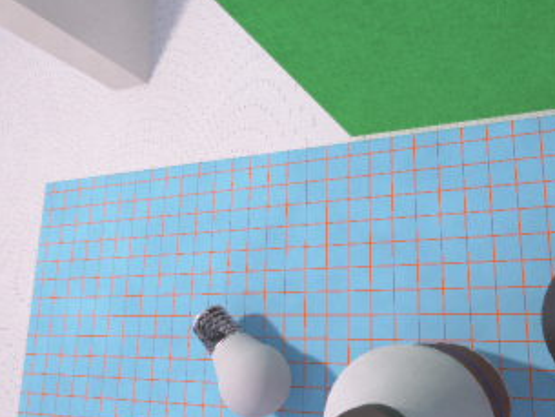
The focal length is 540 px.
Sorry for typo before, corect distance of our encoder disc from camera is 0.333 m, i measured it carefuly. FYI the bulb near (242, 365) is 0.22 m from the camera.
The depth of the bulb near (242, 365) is 0.22 m.
